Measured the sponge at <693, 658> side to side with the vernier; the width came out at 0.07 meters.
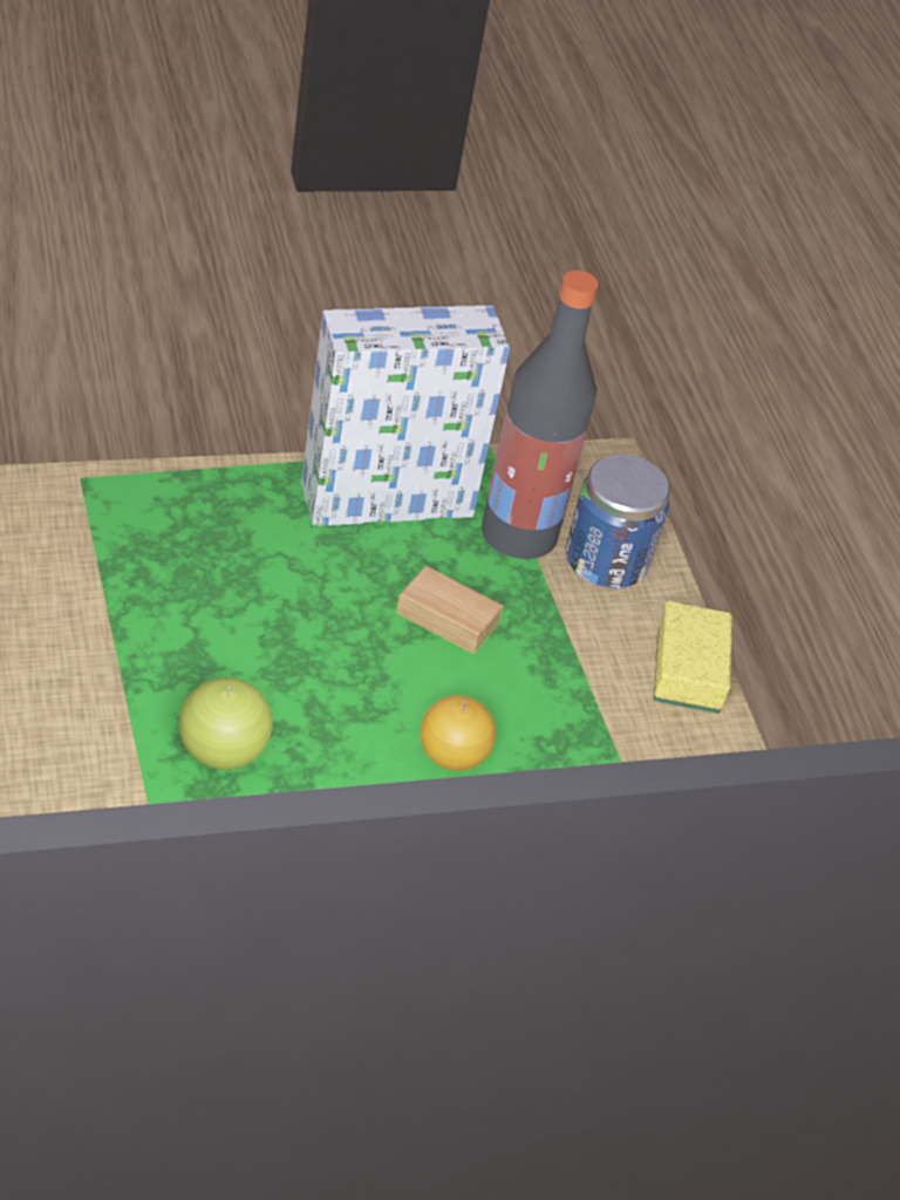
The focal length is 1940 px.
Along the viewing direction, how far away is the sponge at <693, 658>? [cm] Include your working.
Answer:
True size = 7.0 cm (given)
Opposite edges: (657, 655), (731, 660)
Apparent size = √((731 − 657)² + (660 − 655)²) = 74 px
Depth = focal length × true size / apparent size = 1940 × 7.0 / 74 = 183.5 cm
